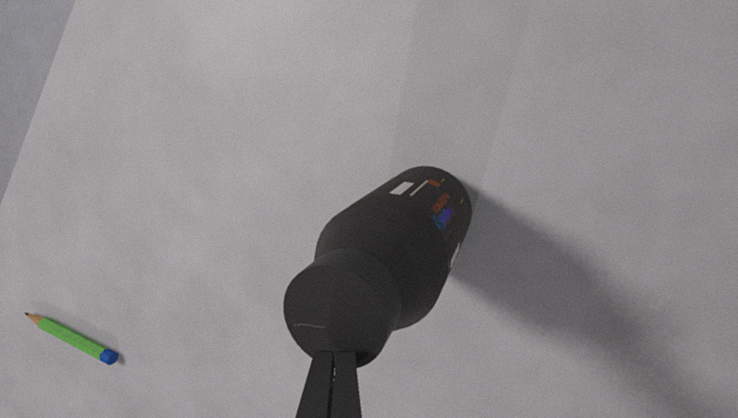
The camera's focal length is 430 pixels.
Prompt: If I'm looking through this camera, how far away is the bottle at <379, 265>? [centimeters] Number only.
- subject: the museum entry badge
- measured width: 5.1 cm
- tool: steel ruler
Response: 11.8

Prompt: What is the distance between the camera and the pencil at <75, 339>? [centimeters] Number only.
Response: 32.7

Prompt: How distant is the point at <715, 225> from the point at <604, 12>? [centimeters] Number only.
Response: 9.7

